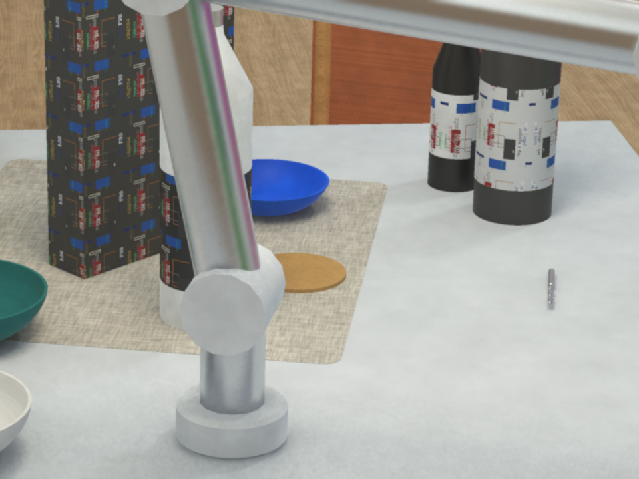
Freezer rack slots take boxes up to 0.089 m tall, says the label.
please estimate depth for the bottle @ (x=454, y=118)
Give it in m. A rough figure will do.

2.5

